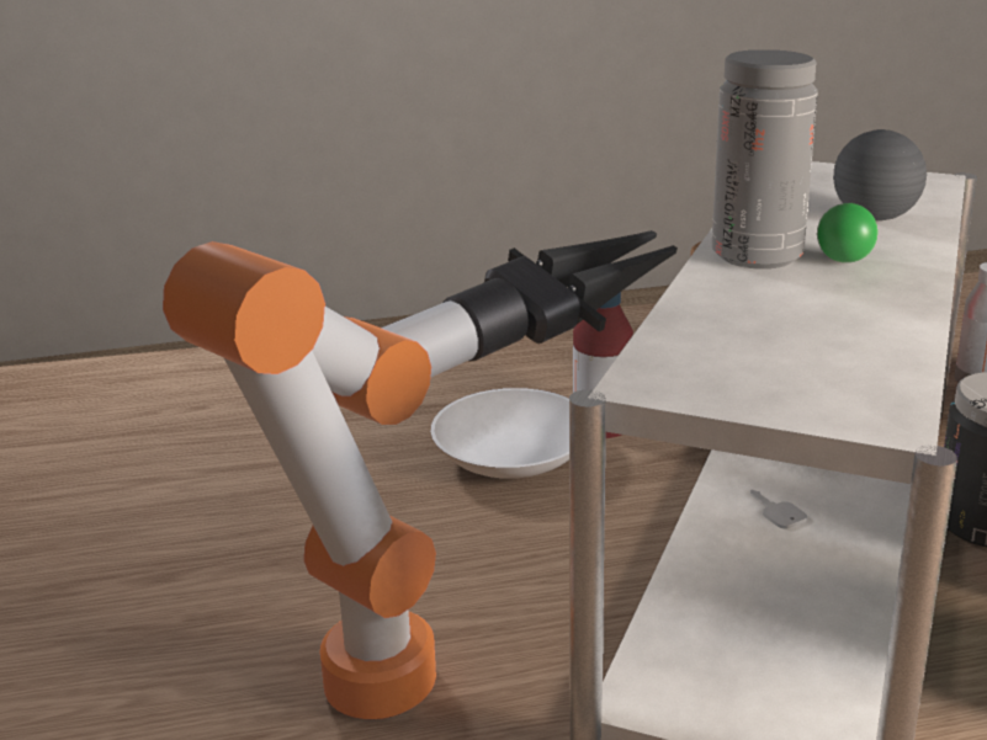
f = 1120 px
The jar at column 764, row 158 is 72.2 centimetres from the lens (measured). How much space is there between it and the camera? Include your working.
Distance ≈ 72.2 cm, as given
There's nothing to calculate: the depth is 72.2 cm.
